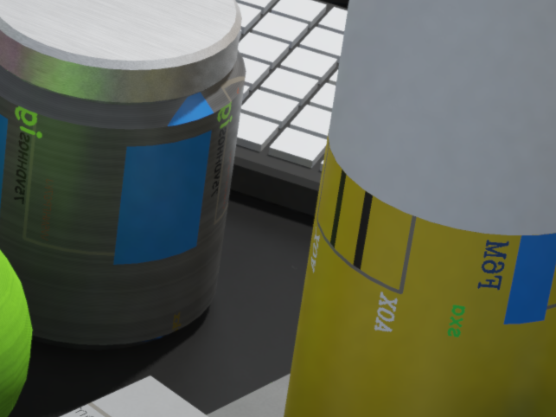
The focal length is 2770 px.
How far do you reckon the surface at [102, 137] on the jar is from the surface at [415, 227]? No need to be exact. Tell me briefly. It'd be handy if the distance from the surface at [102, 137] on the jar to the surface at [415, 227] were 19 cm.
Straight line: 17 cm.
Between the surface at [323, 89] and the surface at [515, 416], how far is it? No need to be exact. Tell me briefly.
31 cm
